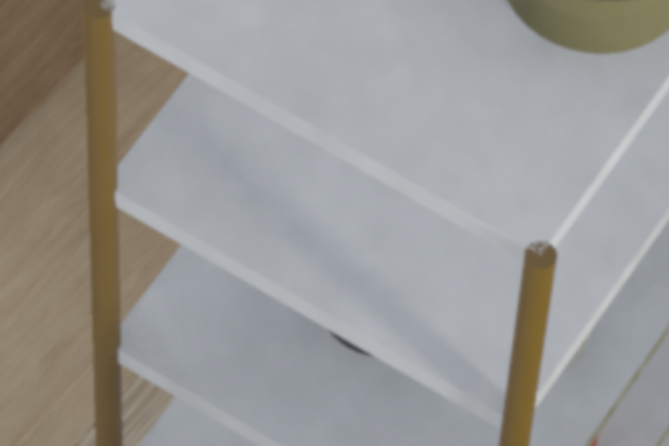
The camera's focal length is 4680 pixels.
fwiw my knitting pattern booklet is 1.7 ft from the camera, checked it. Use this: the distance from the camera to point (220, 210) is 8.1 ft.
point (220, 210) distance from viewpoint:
8.1 ft.
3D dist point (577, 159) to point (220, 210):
0.8 ft.
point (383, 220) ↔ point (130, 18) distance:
0.7 ft.
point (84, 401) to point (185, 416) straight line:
4.1 ft.
